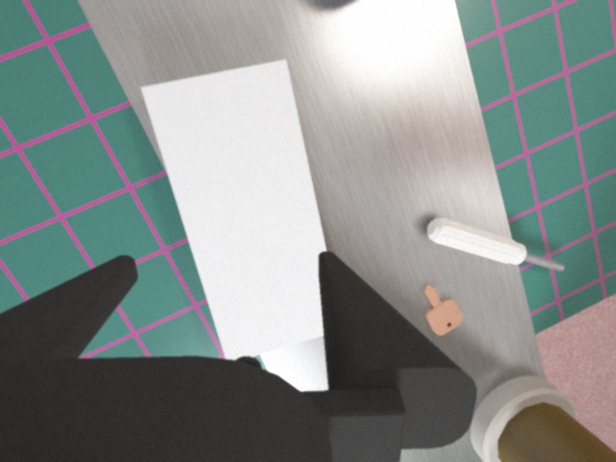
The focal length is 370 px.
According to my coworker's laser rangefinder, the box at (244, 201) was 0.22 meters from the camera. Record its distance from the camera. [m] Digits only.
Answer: 0.22
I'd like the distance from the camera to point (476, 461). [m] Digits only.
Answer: 0.339
